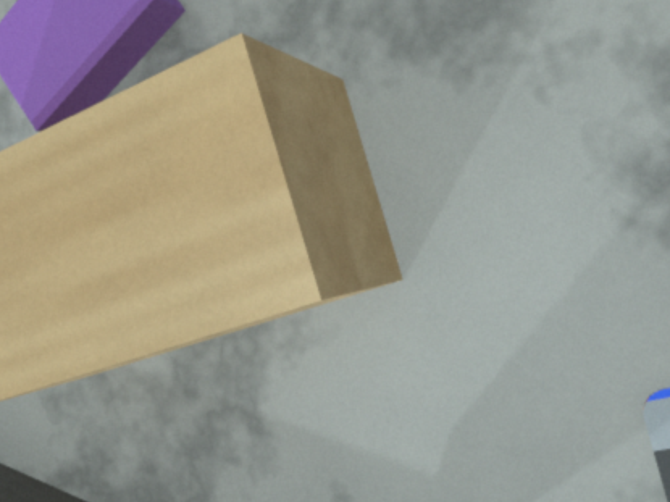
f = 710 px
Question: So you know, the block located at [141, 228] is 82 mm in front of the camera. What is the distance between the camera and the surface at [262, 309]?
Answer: 76 mm.

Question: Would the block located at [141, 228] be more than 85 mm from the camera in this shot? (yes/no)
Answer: No.

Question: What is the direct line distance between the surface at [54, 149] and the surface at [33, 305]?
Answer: 19 mm.

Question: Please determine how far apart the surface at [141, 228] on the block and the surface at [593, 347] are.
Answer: 56 mm.

